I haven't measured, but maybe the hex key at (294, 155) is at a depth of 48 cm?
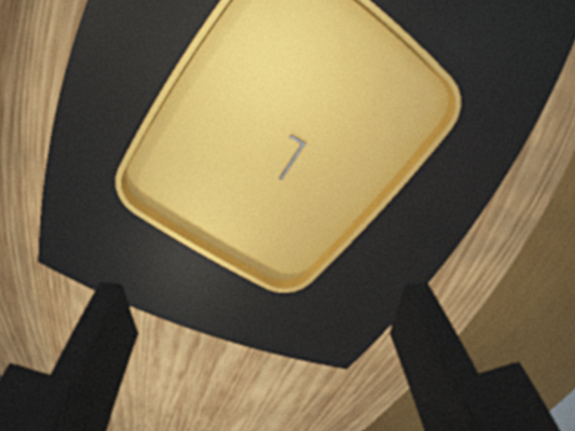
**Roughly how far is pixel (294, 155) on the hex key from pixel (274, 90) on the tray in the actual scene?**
About 5.1 cm.

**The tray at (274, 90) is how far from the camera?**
About 22.7 cm.

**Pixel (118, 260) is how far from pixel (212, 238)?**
About 10.3 cm.

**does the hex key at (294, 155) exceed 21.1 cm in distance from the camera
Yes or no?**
Yes.

